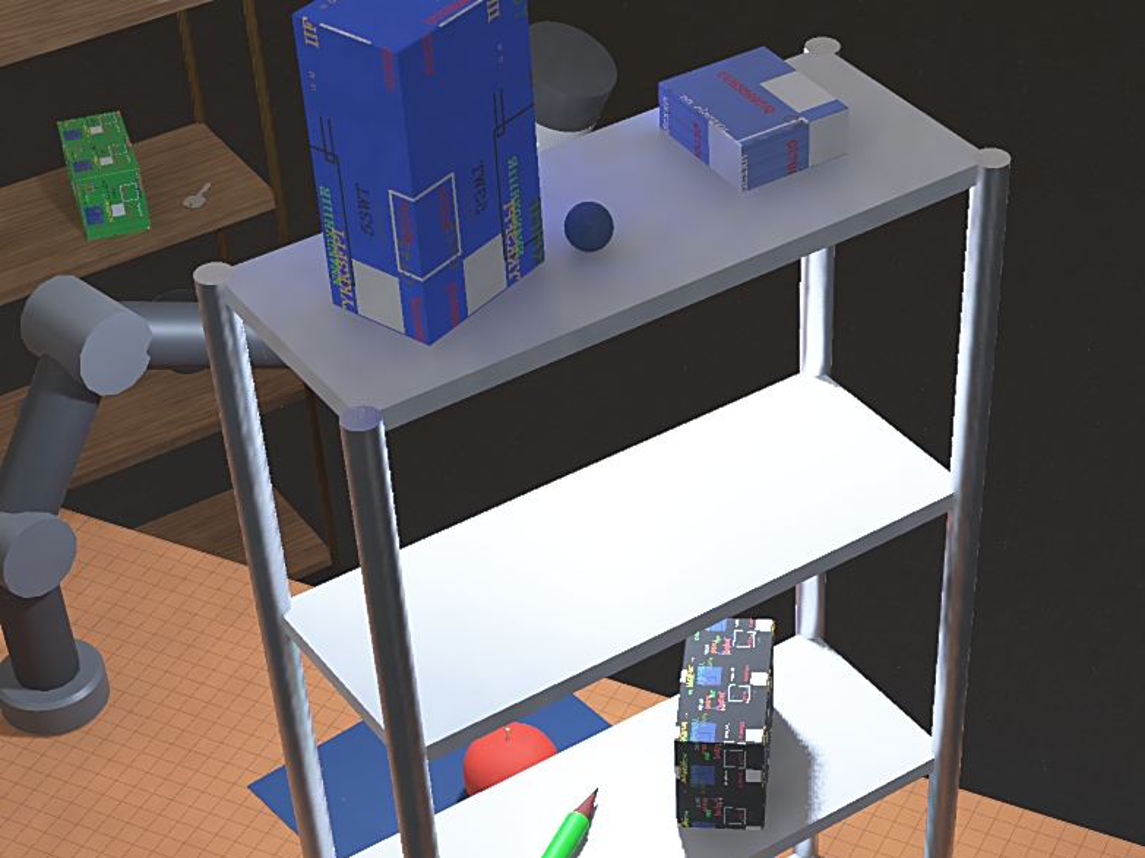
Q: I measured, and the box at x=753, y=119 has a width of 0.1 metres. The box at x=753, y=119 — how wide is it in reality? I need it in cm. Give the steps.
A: Physical span ≈ 10.0 cm (given)
There's nothing to calculate: the width is 10.0 cm.
